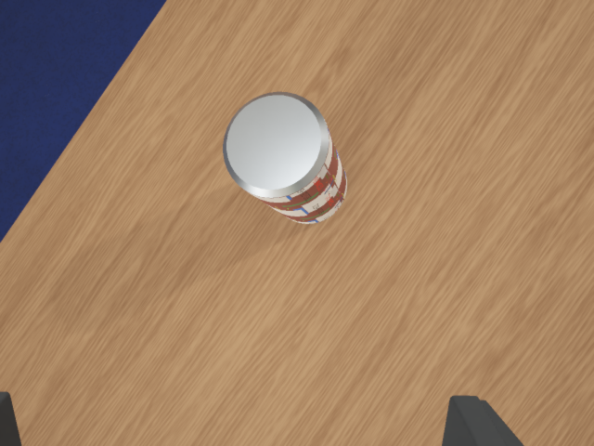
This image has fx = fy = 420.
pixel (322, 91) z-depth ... 37.9 centimetres
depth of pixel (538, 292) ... 32.1 centimetres
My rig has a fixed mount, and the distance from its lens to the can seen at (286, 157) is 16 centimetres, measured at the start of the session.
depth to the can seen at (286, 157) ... 16 centimetres
